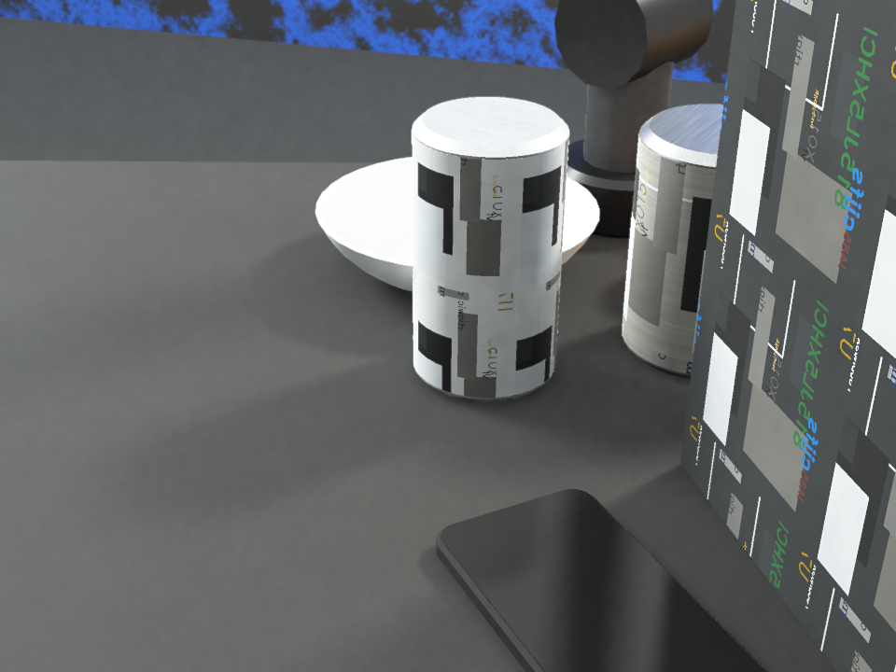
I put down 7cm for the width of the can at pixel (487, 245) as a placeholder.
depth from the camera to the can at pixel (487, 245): 52.3cm.
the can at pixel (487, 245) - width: 6.4cm.
